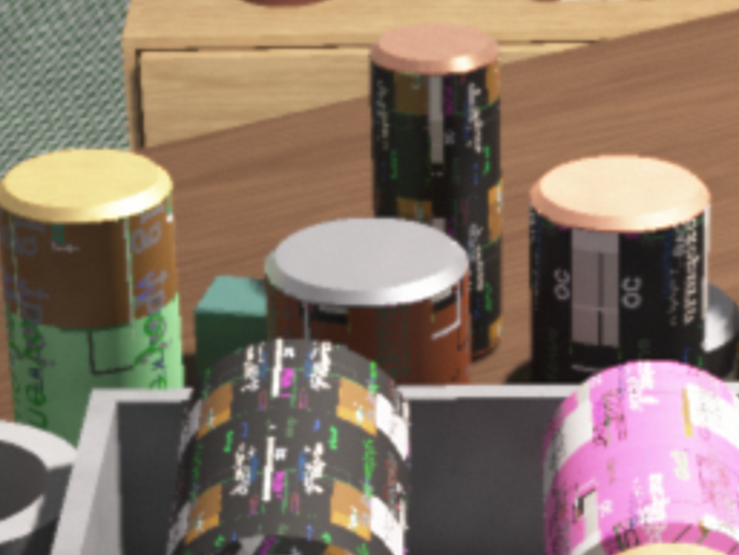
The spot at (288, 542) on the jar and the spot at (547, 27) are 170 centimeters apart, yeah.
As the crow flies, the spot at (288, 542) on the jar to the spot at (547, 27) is 170 centimeters.
